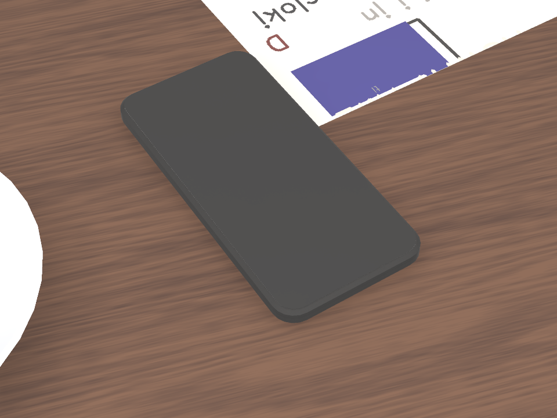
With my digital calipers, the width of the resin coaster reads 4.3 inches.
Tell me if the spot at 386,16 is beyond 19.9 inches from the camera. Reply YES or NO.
YES.
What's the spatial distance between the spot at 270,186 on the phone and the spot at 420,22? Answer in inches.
Roughly 5.3 inches.
